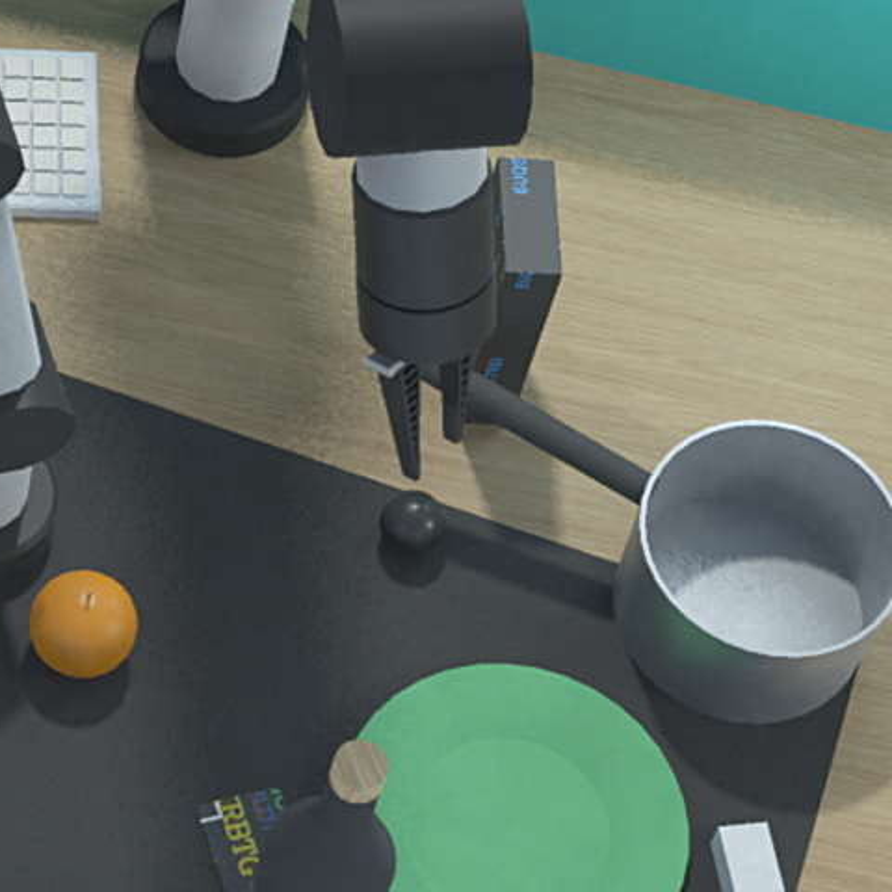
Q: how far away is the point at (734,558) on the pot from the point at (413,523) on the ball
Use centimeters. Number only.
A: 22
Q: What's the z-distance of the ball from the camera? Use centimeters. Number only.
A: 270
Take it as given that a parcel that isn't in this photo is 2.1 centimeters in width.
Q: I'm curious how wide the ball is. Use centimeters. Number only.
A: 4
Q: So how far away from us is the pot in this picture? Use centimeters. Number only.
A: 275
